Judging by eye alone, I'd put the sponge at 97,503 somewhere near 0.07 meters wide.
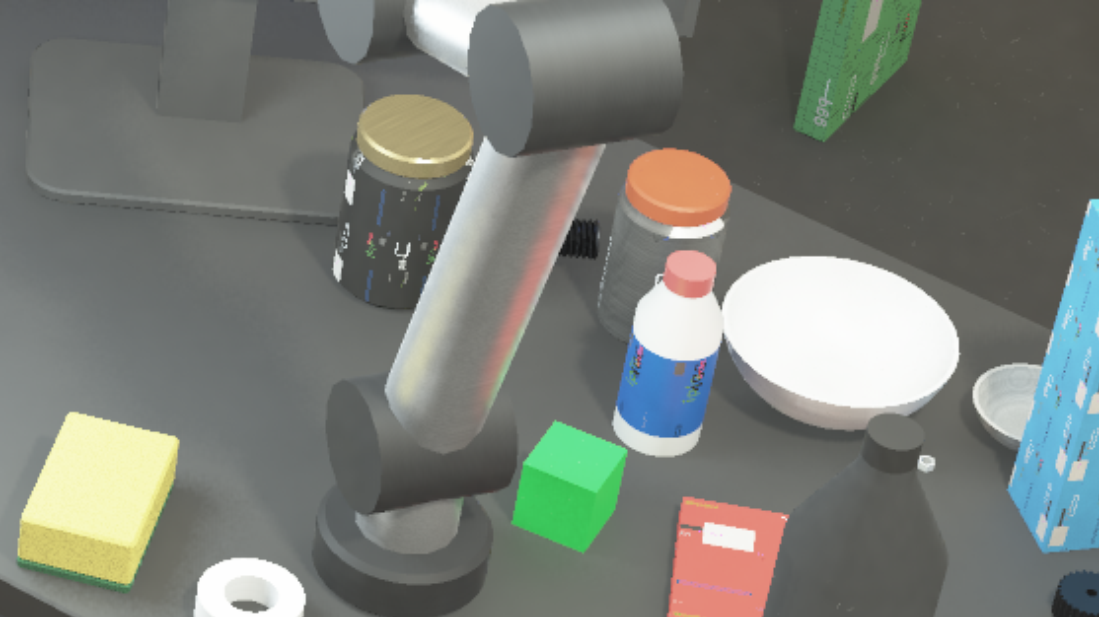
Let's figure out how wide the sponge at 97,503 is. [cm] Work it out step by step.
Distance from the camera ≈ 269.7 cm
Edges: (35, 486), (158, 517)
Size in the image = √((158 − 35)² + (517 − 486)²) = 127 px
Focal length ≈ 4690 px
Actual size = distance from the camera × size in the image / focal length = 269.7 × 127 / 4690 = 7.3 cm
